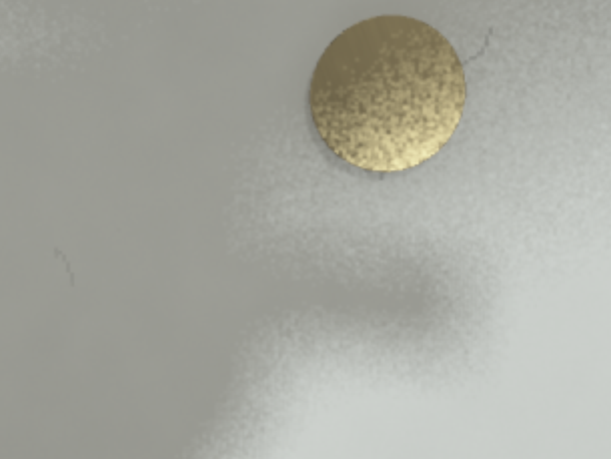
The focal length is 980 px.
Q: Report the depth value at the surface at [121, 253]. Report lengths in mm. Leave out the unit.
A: 167
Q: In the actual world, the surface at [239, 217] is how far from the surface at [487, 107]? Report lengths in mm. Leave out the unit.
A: 45
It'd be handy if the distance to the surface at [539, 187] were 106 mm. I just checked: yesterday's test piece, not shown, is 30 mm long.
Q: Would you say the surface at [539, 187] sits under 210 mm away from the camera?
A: Yes.
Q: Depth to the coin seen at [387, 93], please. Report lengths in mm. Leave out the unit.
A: 165
